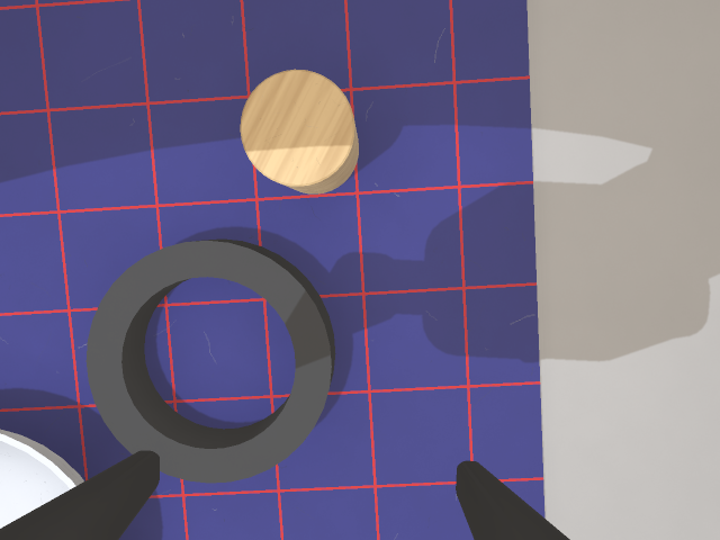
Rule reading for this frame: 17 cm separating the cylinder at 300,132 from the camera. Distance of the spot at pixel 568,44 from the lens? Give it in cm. 21 cm
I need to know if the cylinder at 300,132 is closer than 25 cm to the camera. Yes
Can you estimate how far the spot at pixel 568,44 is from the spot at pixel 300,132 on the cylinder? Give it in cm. 12 cm
